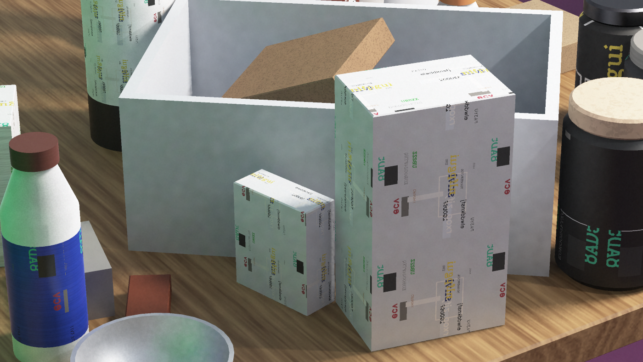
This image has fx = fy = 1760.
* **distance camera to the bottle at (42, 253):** 109.2 centimeters.
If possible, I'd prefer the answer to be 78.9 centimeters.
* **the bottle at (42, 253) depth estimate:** 109.2 centimeters.
